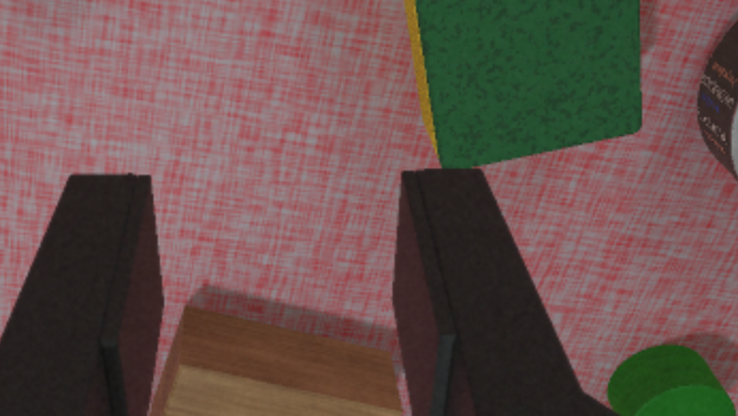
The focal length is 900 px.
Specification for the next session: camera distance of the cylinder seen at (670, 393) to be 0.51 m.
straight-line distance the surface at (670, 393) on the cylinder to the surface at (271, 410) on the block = 0.16 m
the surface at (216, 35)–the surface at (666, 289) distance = 0.22 m
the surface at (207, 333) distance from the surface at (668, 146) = 0.19 m
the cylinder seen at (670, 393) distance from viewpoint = 0.38 m
